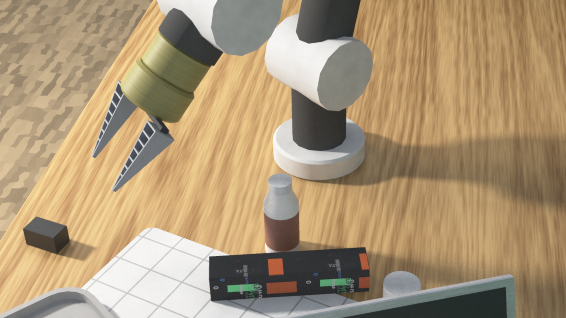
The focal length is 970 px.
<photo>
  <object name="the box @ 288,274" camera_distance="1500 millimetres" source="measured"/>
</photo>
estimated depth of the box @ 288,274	1500 millimetres
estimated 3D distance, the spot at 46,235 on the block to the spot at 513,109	960 millimetres
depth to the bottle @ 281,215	1549 millimetres
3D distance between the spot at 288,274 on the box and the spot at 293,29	460 millimetres
